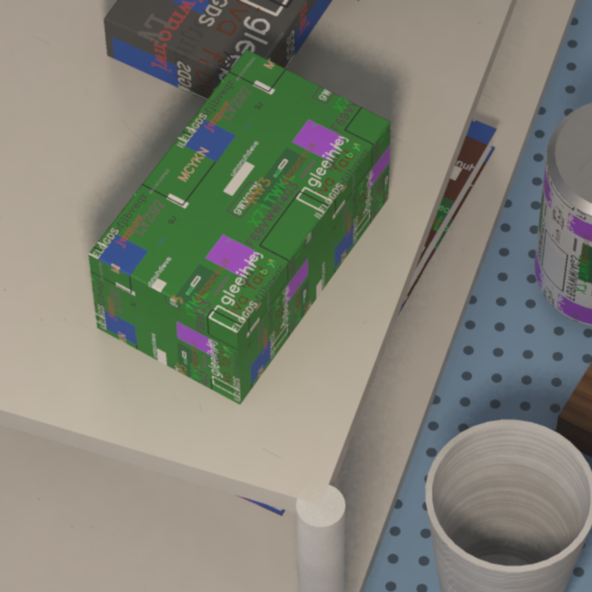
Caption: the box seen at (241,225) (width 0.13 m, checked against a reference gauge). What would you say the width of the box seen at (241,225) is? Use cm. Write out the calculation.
Real size ~ 13.0 cm (given)
Answer: 13.0 cm
